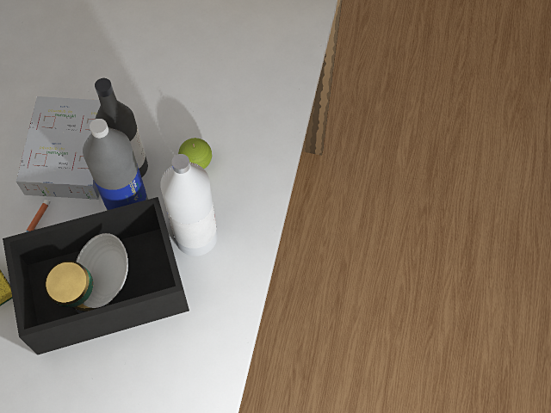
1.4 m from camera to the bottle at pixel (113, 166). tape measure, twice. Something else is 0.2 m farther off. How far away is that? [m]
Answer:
That comes to 1.6 m.
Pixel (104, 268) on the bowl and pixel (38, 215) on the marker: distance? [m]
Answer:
It comes to 0.22 m.
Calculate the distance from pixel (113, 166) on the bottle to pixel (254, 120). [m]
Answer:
Straight line: 0.44 m.
